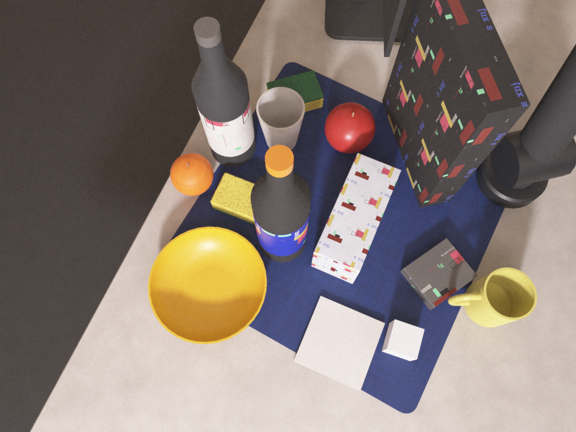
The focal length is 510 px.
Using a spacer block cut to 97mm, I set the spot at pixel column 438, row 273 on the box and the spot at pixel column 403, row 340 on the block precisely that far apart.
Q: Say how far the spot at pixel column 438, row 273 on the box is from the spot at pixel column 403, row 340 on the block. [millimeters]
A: 97mm.
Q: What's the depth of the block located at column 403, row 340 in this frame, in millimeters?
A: Approx. 584mm.
